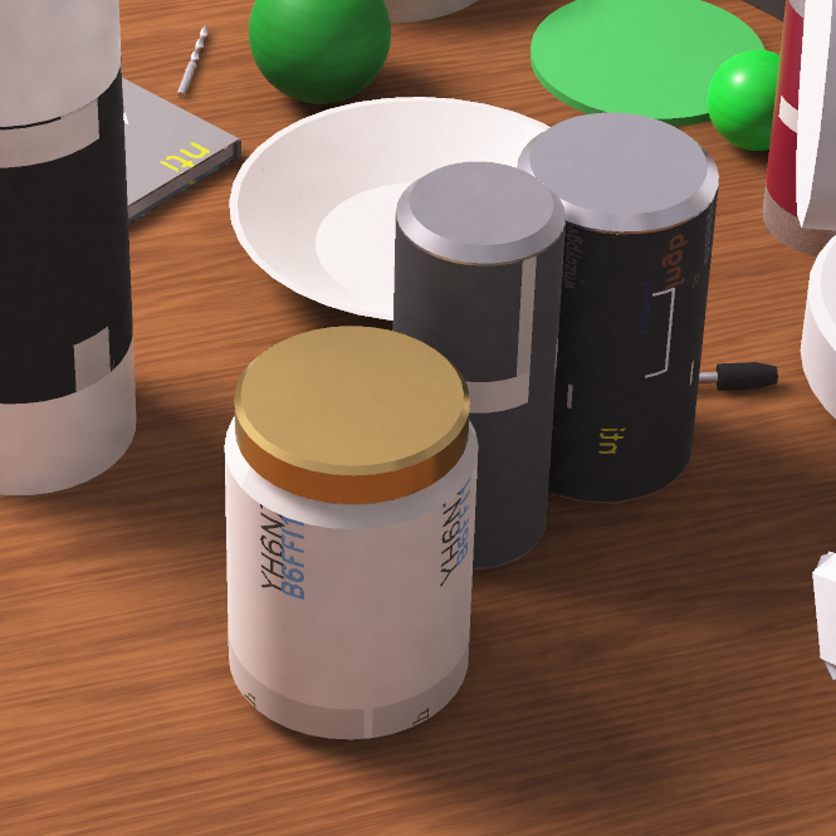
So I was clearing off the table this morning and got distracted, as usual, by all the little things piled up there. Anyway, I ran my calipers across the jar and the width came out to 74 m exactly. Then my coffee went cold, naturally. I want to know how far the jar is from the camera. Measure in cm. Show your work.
74 m can't be right, so I'll go by the picture.
Real size ≈ 7.4 cm
Edge pixels: (226, 532), (473, 532)
Size in the image = 473 - 226 = 247 px
Focal length ≈ 3100 px
Distance = focal length * real size / size in the image = 3100 * 7.4 / 247 = 92.9 cm
